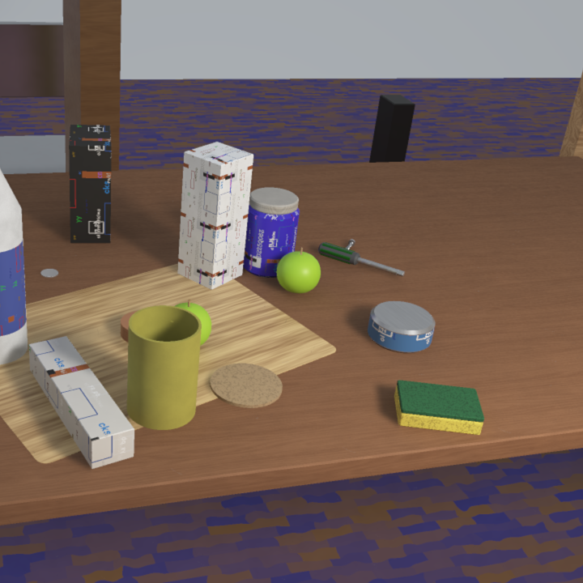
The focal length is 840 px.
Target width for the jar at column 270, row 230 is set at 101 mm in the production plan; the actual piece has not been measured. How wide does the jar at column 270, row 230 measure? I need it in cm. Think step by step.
Depth ≈ 123.2 cm
Edges: (246, 230), (295, 235)
Span in the image = √((295 - 246)² + (235 - 230)²) = 49 px
Real span = depth × span in the image / focal length = 123.2 × 49 / 840 = 7.2 cm
